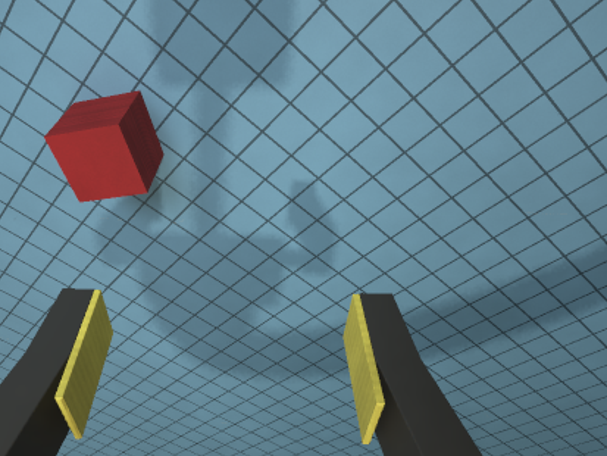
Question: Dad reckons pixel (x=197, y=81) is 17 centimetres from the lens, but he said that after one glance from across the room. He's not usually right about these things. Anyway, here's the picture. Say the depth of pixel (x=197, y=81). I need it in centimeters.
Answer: Around 20.5 centimetres

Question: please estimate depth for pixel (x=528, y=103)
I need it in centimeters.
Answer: Around 21.8 centimetres

